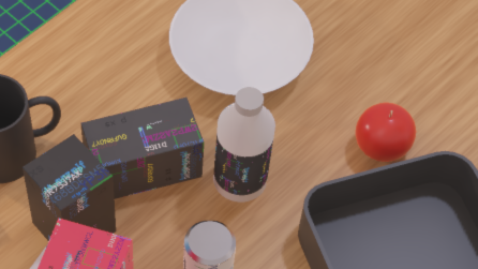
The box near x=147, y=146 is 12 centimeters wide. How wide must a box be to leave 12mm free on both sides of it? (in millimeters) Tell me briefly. It works out to 144mm.
